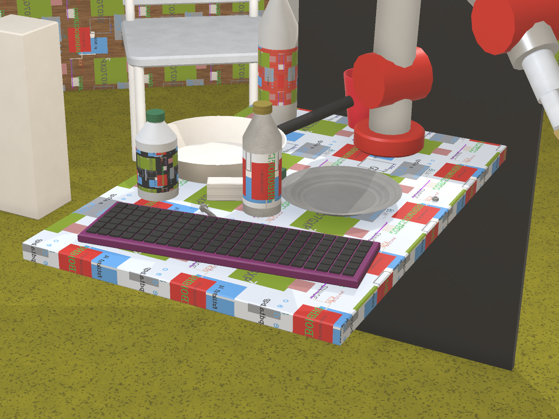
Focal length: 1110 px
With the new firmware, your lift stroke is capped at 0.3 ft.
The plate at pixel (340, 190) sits 6.1 ft from the camera.
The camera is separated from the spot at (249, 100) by 11.7 ft.
